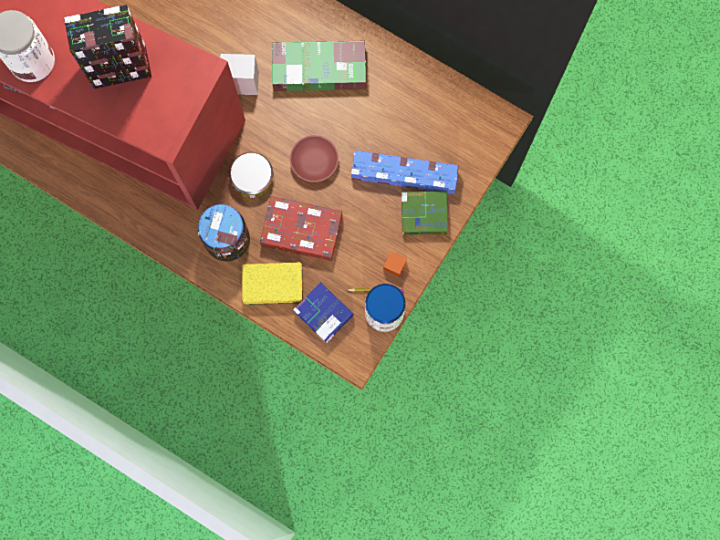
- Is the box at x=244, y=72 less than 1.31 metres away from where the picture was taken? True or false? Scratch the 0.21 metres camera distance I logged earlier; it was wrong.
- False
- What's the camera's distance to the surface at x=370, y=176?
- It's roughly 2.32 metres from the lens.
